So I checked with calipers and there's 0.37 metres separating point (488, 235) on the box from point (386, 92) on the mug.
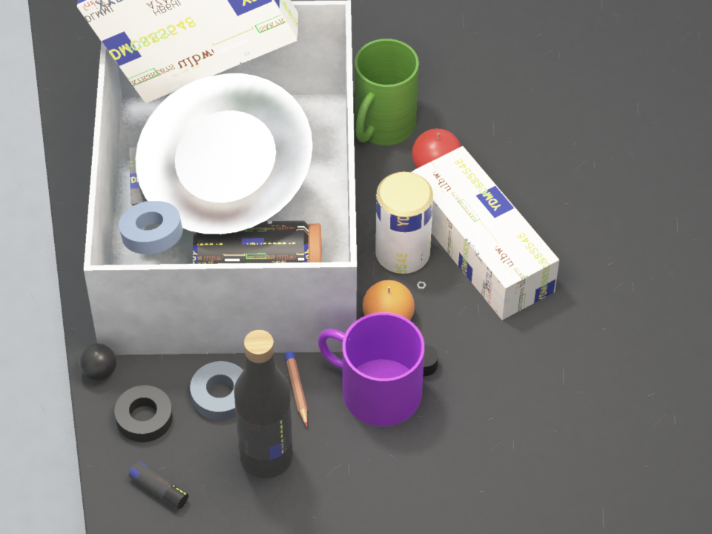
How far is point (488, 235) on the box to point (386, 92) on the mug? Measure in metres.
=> 0.37 metres
